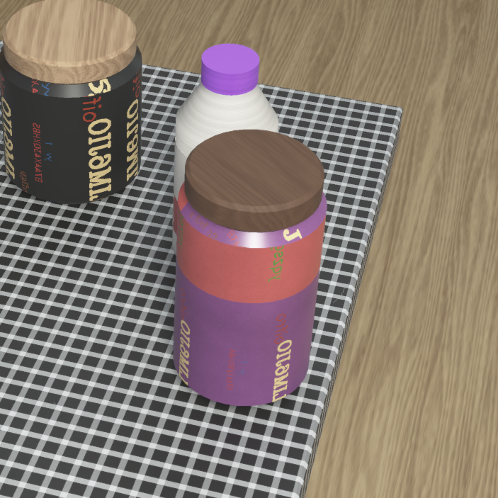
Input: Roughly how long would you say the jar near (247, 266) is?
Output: ~13.7 cm
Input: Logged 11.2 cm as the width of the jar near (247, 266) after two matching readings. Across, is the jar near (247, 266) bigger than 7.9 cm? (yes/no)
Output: Yes
